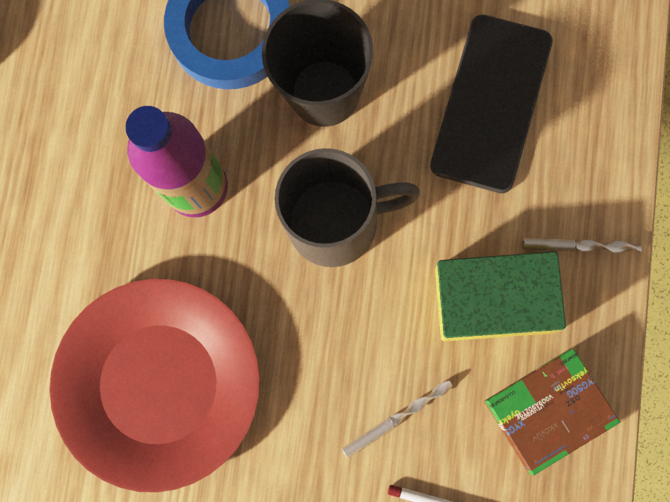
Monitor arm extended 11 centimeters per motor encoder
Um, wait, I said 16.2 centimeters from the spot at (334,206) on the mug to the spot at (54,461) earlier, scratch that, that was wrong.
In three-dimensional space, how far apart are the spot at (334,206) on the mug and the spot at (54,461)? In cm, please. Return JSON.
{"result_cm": 32.2}

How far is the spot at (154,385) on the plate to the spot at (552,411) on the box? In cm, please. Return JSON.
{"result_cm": 33.1}

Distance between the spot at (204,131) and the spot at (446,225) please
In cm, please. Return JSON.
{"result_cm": 23}

